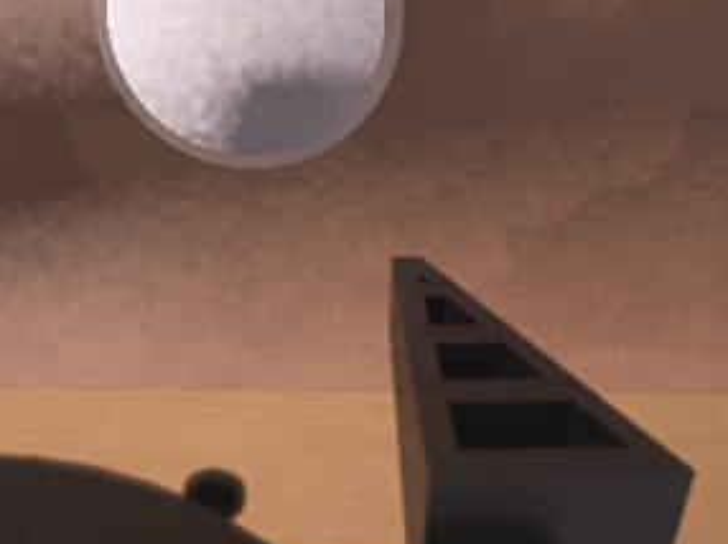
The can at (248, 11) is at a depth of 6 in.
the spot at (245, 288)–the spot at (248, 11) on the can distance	6 in.
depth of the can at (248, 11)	6 in.
